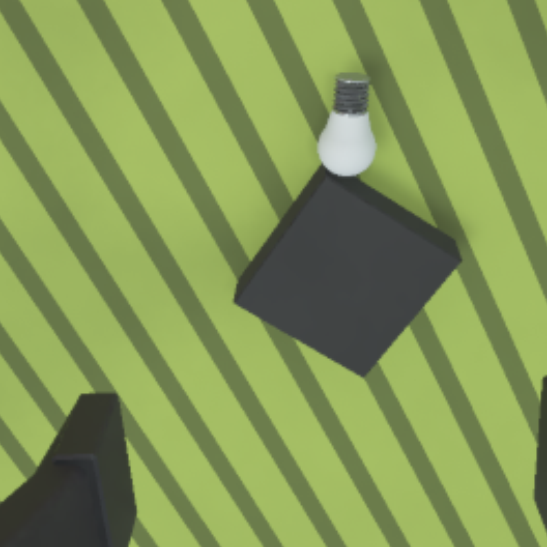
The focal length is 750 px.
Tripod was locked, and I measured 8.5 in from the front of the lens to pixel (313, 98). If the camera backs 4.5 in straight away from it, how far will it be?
13 in.

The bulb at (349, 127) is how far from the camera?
8.1 in.

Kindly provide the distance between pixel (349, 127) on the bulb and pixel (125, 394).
5.1 in.

